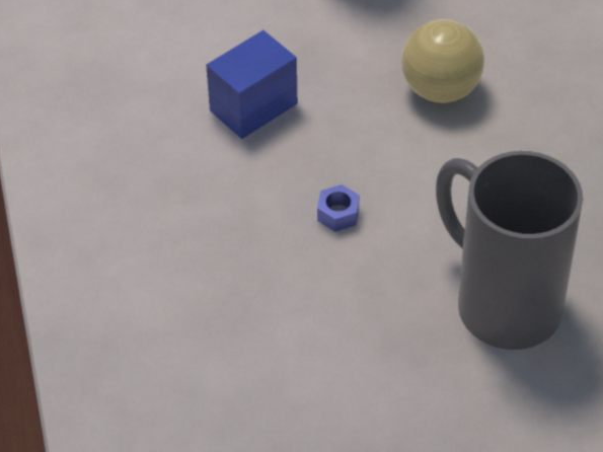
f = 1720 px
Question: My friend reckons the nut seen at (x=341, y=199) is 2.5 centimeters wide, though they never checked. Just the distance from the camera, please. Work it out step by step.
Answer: Physical size ≈ 2.7 cm
Edge pixels: (317, 208), (359, 208)
Size in pixels = 359 − 317 = 42 px
Distance from the camera = focal length × physical size ÷ size in pixels = 1720 × 2.7 ÷ 42 = 110.6 cm
